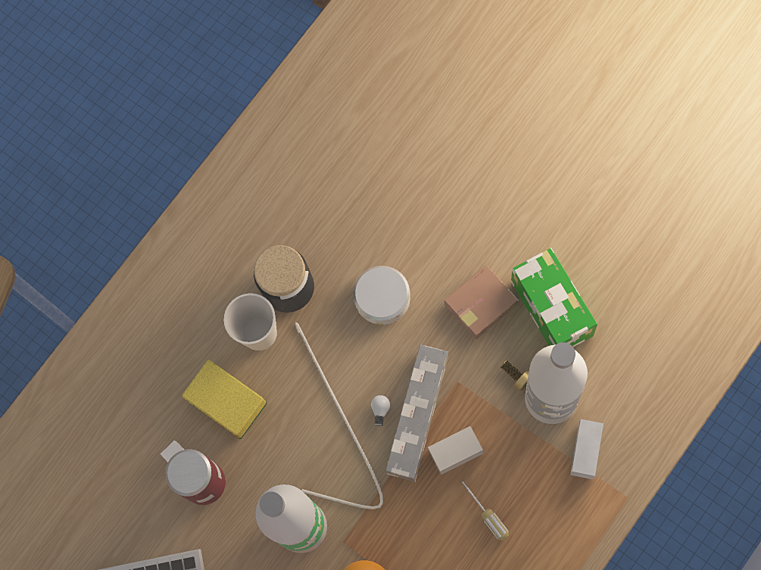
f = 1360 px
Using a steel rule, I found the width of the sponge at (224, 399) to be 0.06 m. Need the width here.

0.06 m

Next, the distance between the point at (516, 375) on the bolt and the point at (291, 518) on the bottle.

0.37 m

